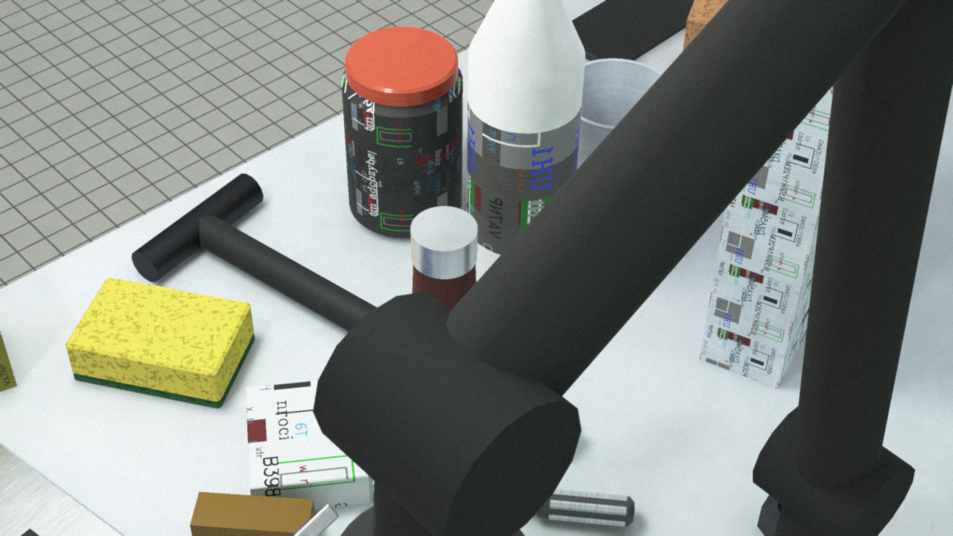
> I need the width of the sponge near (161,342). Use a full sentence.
The width of the sponge near (161,342) is 7.4 cm.
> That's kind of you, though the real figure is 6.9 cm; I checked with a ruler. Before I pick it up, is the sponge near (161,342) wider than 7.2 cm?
no
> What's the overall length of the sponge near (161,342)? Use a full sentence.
The true length of the sponge near (161,342), not its pixel size, is 10.4 cm.
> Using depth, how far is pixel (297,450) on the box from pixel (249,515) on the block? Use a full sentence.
A straight line from pixel (297,450) on the box to pixel (249,515) on the block would be 5 cm long.
